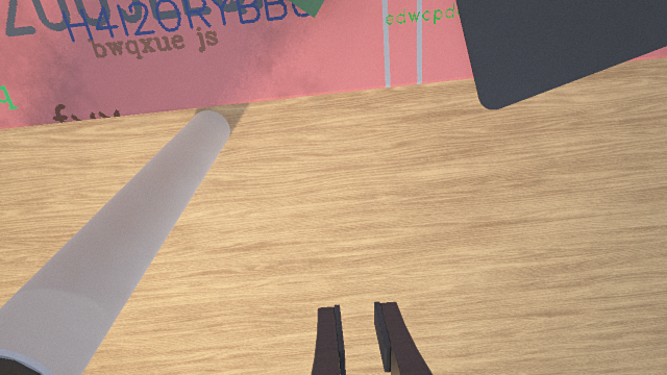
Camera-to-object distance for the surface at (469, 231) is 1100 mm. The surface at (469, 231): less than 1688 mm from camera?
yes
